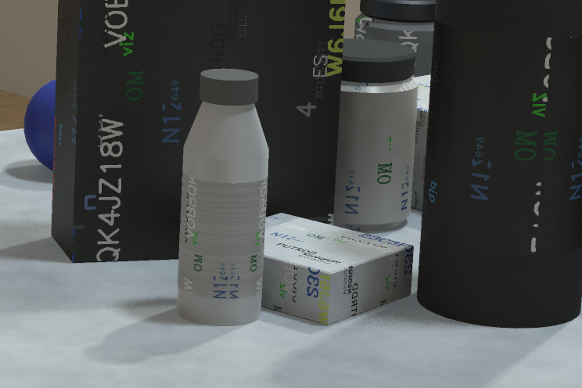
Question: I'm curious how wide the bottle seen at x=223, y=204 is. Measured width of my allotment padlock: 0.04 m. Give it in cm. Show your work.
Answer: Distance ≈ 120.6 cm
Edges: (181, 195), (266, 199)
Span in pixels = √((266 − 181)² + (199 − 195)²) = 85 px
Focal length ≈ 2340 px
Real span = distance × span in pixels / focal length = 120.6 × 85 / 2340 = 4.4 cm
